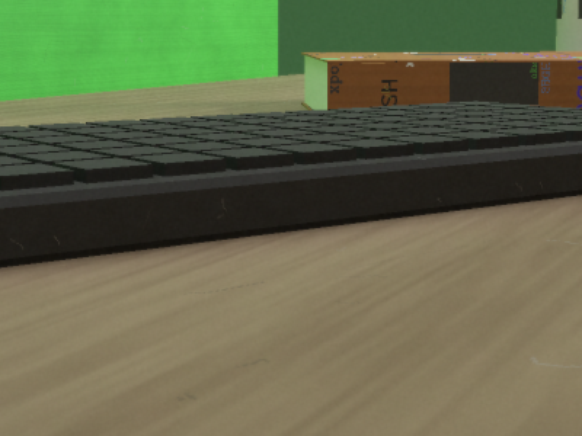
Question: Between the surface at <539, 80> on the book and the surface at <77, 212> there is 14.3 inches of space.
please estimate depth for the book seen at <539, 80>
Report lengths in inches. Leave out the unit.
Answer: 22.4

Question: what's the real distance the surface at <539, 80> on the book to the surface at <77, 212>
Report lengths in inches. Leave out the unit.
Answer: 14.3

